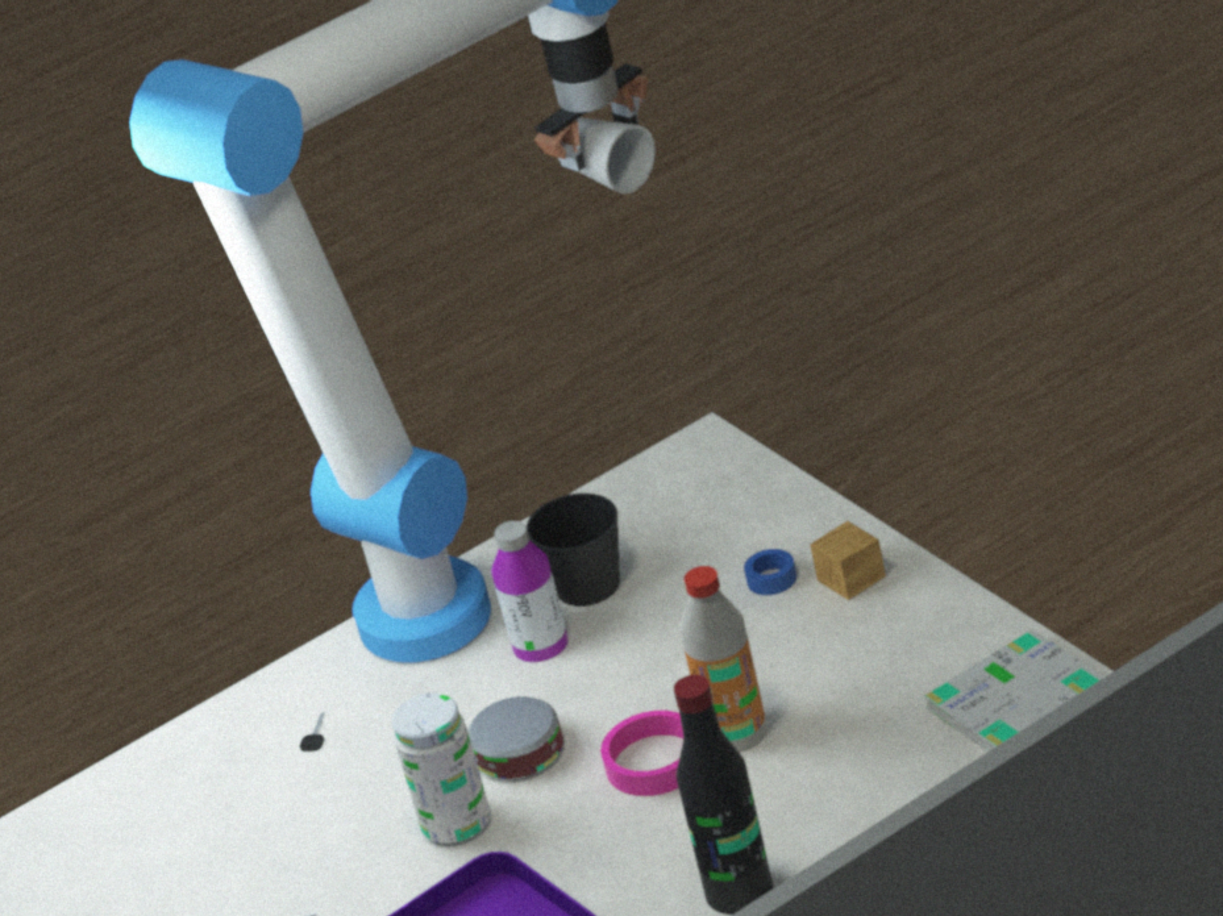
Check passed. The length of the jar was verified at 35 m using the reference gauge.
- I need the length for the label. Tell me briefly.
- That 35 m doesn't fit this picture. I'd estimate 0.14 m.
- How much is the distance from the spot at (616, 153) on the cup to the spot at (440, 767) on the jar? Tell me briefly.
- Around 0.72 m.
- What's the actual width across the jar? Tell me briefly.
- That'd be about 0.06 m.
